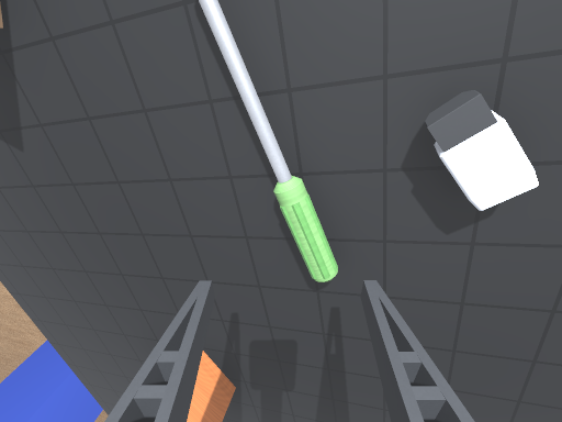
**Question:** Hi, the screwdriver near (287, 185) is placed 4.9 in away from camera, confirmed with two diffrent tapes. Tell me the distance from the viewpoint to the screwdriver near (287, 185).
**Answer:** The camera is separated from the screwdriver near (287, 185) by 4.9 in.

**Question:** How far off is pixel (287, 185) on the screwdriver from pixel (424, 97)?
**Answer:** A straight line from pixel (287, 185) on the screwdriver to pixel (424, 97) would be 2.4 in long.

